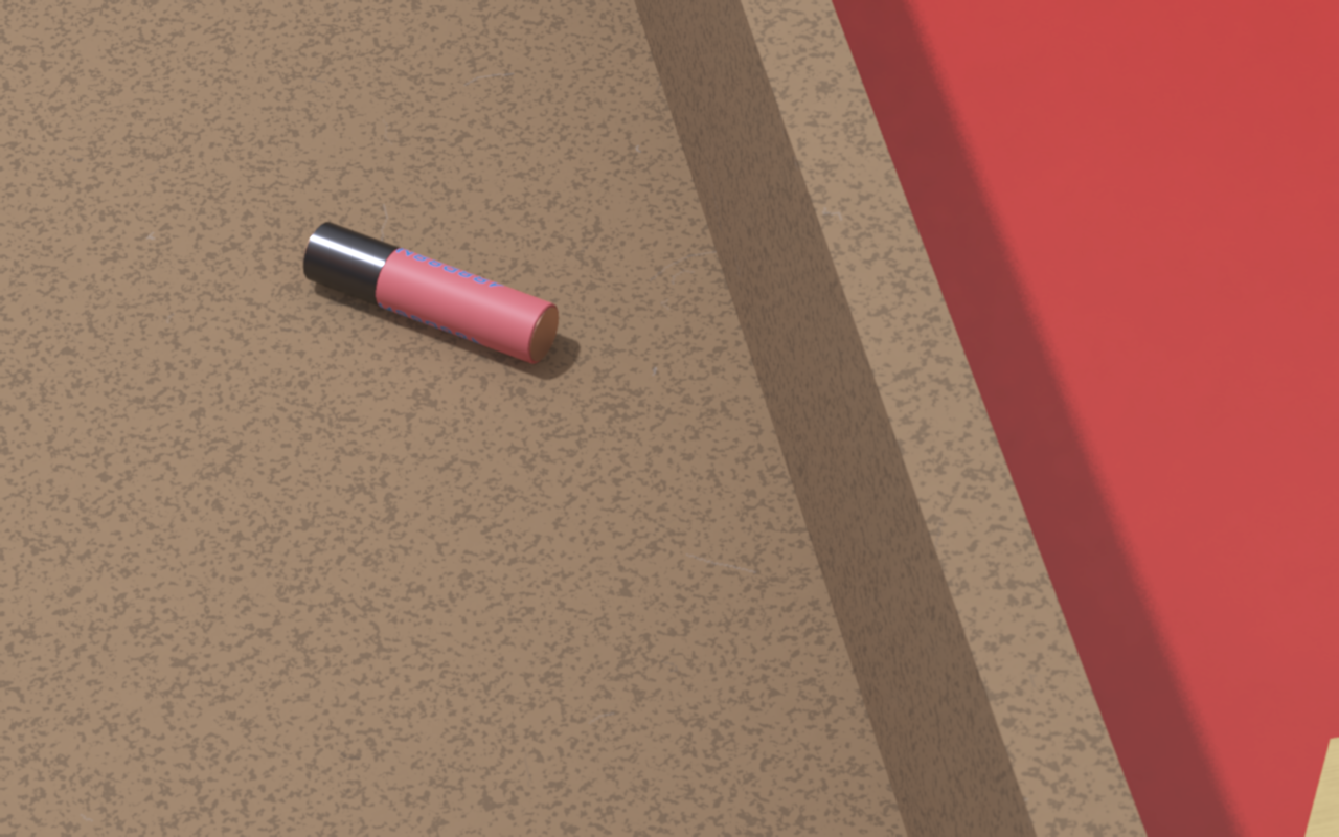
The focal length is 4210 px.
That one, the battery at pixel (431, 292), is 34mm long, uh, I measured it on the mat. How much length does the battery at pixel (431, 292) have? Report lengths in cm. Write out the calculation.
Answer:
True size = 3.4 cm (given)
There's nothing to calculate: the length is 3.4 cm.
